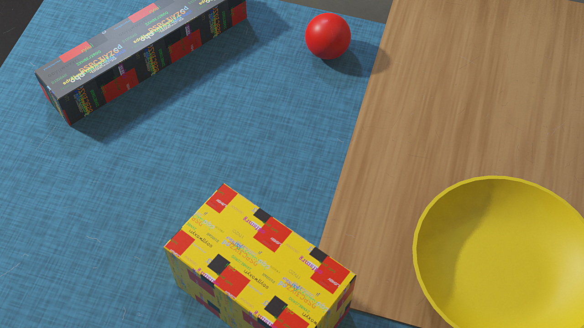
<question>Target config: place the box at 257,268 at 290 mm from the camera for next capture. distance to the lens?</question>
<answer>Roughly 499 mm.</answer>
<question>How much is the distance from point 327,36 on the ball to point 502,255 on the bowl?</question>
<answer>Just about 246 mm.</answer>
